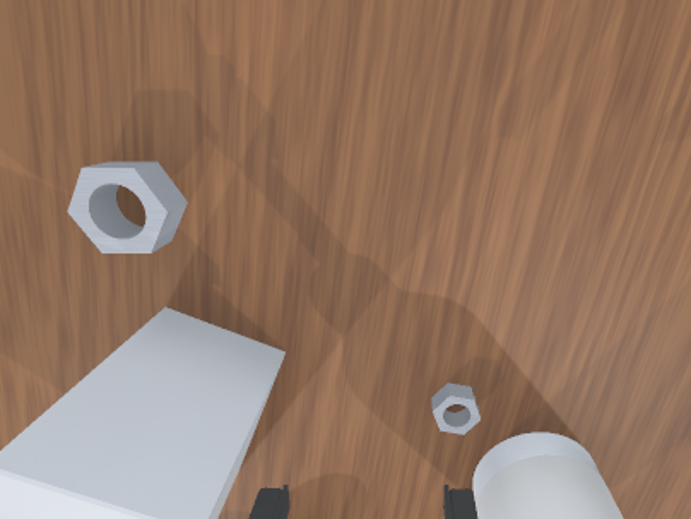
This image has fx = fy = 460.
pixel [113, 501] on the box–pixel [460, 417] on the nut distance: 0.139 m
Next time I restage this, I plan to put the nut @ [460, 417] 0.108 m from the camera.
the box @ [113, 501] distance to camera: 0.124 m
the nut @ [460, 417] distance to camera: 0.205 m
